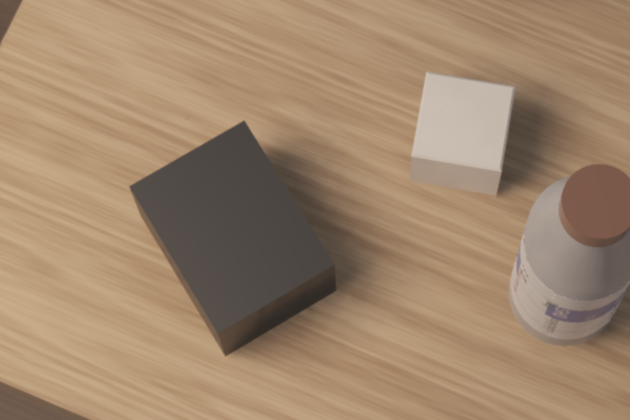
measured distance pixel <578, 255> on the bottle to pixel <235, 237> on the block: 16.3 cm
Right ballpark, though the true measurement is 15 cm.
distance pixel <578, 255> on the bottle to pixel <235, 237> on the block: 15 cm
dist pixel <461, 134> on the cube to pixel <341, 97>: 6.9 cm
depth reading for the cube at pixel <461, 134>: 83.2 cm
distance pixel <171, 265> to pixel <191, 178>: 4.9 cm
